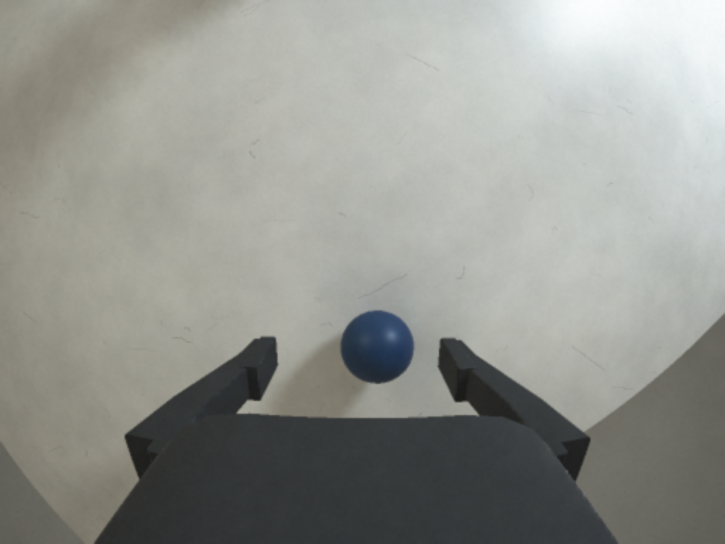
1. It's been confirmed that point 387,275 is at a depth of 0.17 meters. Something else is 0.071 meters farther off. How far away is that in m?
0.241
